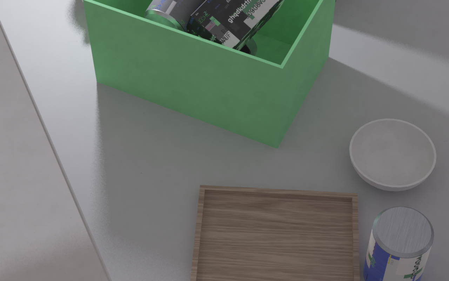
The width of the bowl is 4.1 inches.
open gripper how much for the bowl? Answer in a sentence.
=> It's 4.1 inches.
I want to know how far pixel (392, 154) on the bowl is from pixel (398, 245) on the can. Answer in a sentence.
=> I get 8.4 inches.
